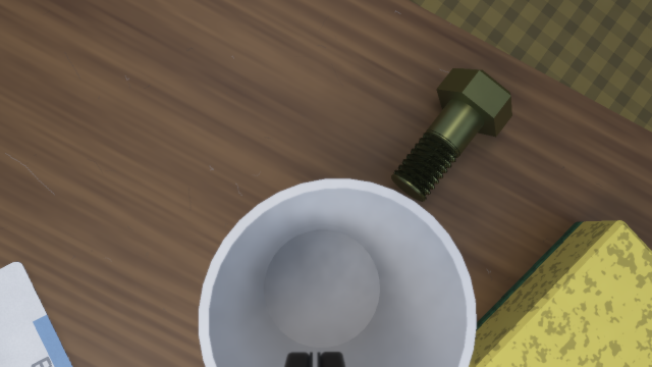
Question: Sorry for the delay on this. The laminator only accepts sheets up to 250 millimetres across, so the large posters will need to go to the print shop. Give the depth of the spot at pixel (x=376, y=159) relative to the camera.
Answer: 263 millimetres

